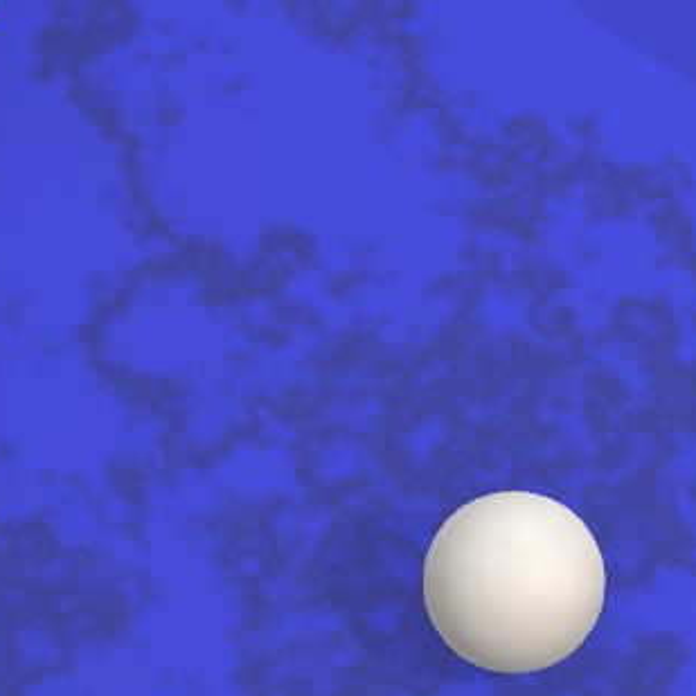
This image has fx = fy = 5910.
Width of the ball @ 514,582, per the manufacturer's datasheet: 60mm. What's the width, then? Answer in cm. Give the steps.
Real size = 6.0 cm, as given
Answer: 6.0 cm
